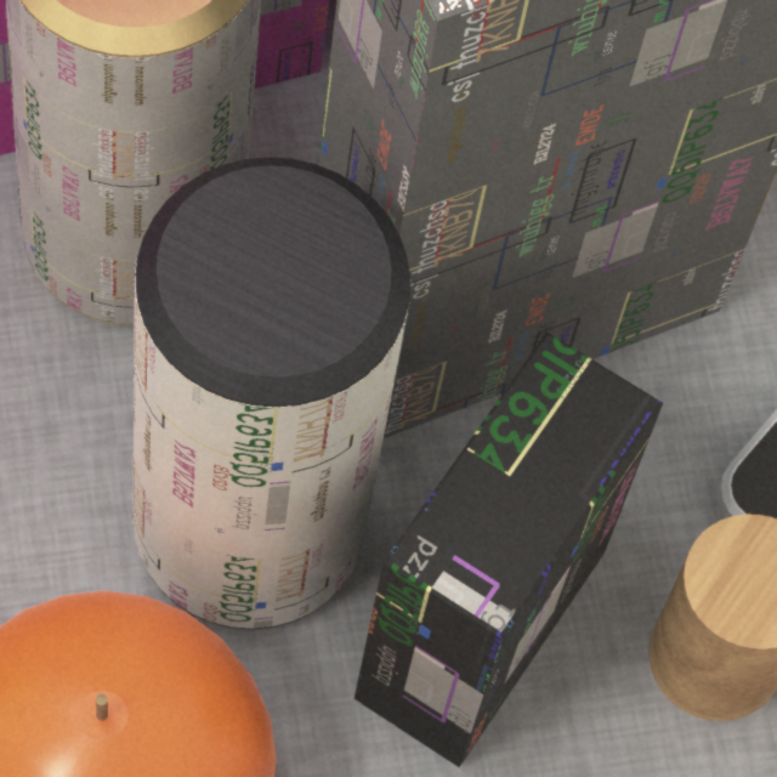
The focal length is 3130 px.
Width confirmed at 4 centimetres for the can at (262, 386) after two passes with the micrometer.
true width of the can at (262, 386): 4 centimetres.
